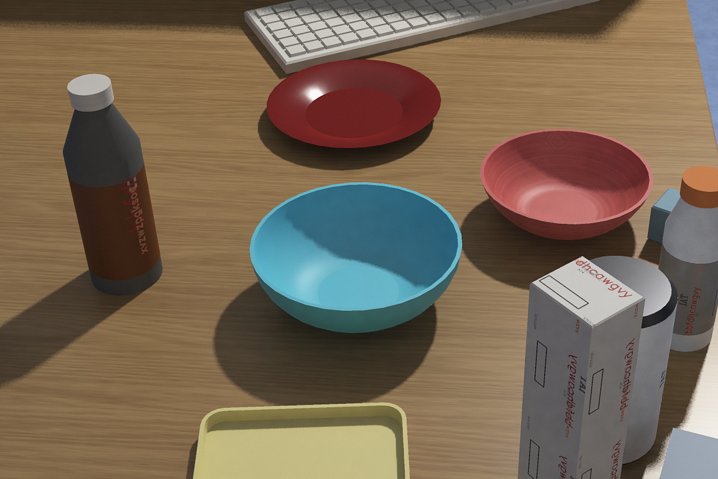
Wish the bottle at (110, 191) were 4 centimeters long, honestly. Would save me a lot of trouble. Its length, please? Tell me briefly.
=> The span of the bottle at (110, 191) along its longest direction is 17 centimeters.
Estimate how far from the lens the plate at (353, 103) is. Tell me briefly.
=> The camera is separated from the plate at (353, 103) by 110 centimeters.
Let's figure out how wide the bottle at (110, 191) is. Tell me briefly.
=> In reality, the bottle at (110, 191) is 5 centimeters wide.
